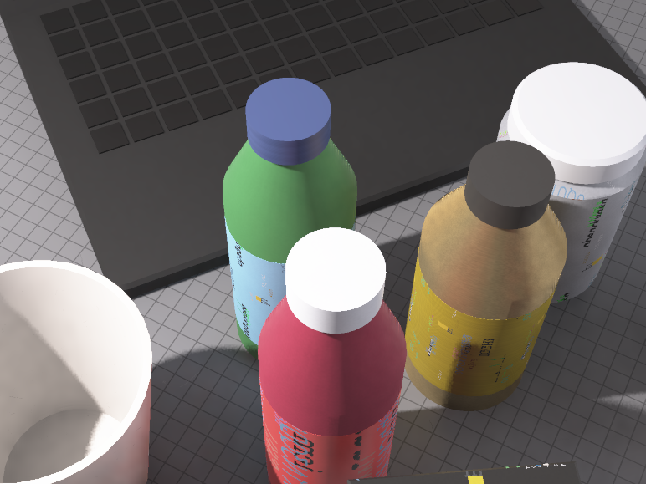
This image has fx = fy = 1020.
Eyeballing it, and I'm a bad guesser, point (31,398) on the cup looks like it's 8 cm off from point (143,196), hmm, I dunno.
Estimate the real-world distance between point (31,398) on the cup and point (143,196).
12.1 cm
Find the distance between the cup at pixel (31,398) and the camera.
43.2 cm
